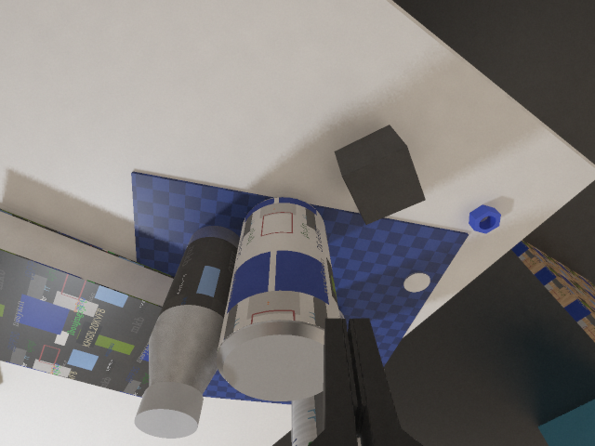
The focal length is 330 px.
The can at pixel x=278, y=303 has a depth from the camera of 157mm.
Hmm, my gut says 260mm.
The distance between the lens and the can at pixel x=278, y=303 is 157mm.
